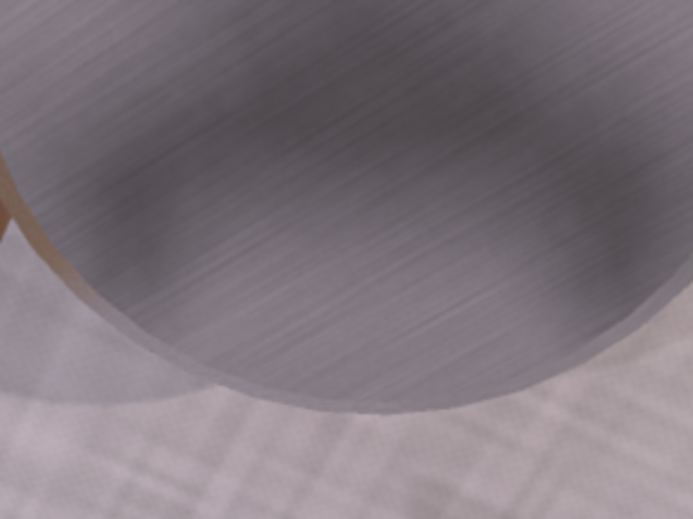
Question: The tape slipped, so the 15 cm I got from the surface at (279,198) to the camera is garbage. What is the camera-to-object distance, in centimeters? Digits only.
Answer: 12.5

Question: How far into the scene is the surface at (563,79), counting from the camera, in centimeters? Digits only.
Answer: 11.9

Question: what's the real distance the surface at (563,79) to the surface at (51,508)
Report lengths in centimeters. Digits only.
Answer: 10.5

